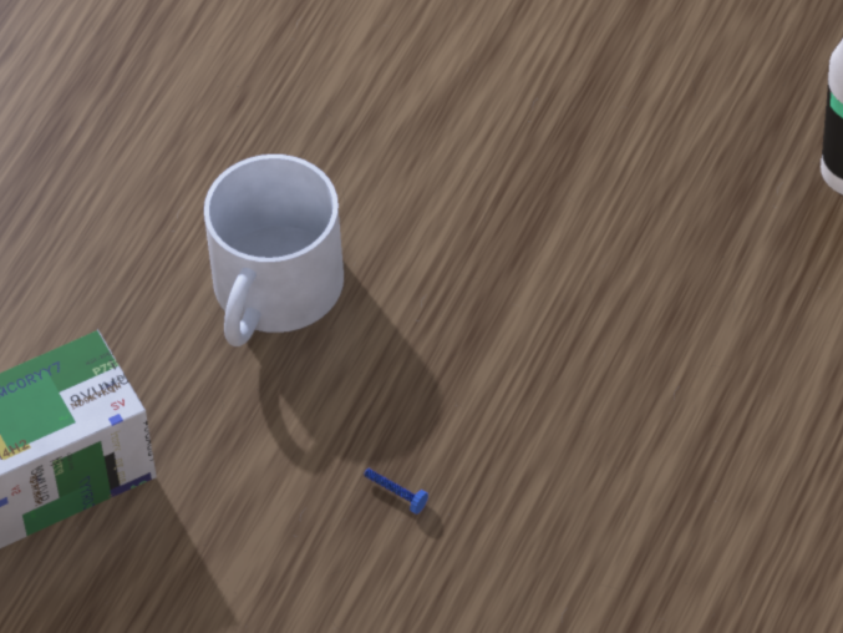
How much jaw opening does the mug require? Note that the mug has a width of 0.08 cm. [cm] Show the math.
0.08 cm can't be right, so I'll go by the picture.
Distance from the camera: about 229.6 cm
Edges: (209, 256), (340, 239)
Size in the image = sqrt((340 - 209)^2 + (256 - 239)^2) = 132 px
Focal length: about 3740 px
Physical size = distance from the camera * size in the image / focal length = 229.6 * 132 / 3740 = 8.1 cm
